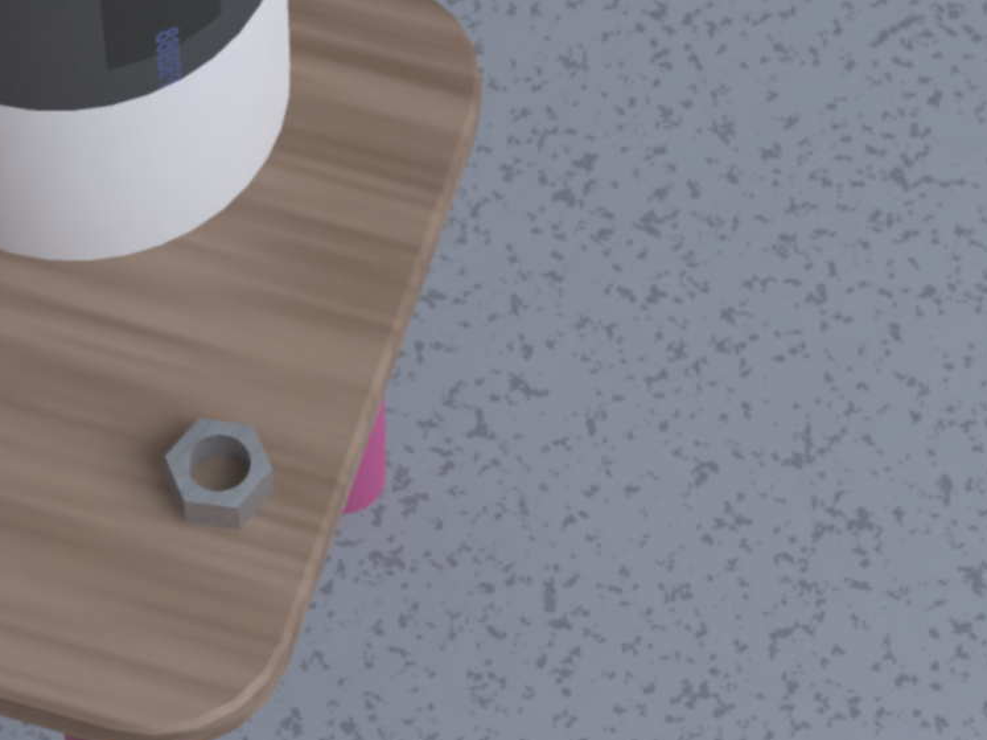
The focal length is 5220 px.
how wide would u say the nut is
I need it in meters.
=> about 0.015 m
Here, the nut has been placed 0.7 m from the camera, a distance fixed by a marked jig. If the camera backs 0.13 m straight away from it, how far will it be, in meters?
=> 0.83 m
